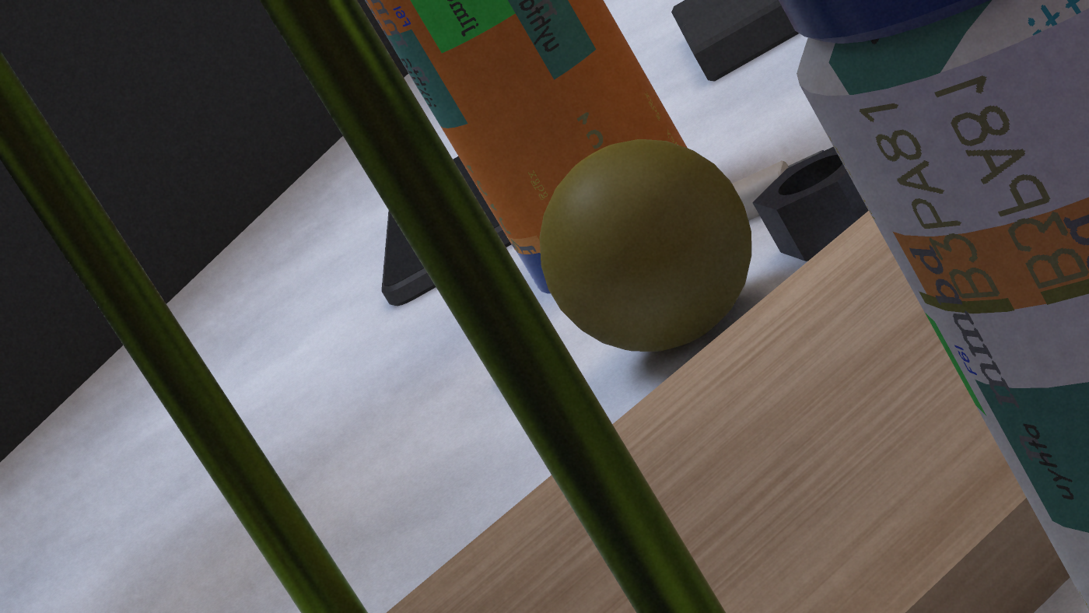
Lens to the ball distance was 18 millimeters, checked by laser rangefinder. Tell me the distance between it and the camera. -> Roughly 603 millimeters. The 18 millimeters figure must have the wrong number or unit.
